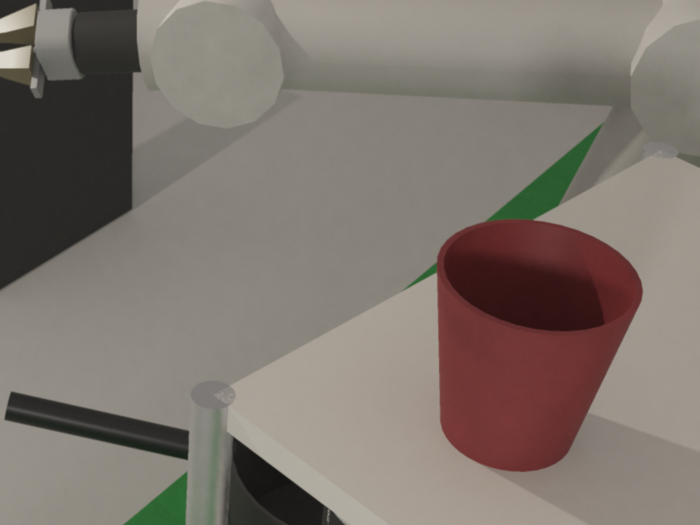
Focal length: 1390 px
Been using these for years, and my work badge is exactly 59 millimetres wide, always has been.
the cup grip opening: 78 millimetres
